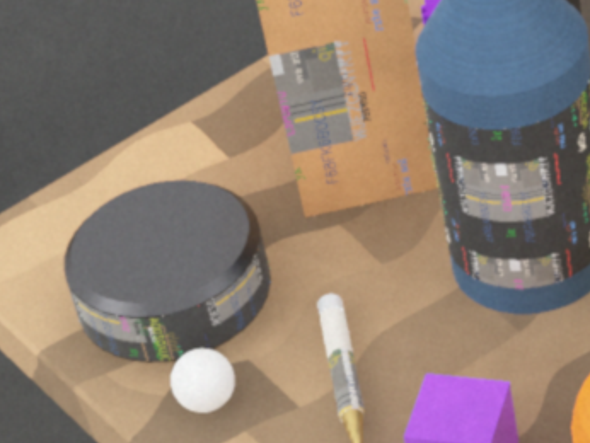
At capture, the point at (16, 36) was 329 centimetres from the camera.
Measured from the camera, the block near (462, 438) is 114 centimetres away.
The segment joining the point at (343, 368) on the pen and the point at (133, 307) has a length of 12 centimetres.
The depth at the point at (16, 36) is 329 centimetres.
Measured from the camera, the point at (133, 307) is 125 centimetres away.
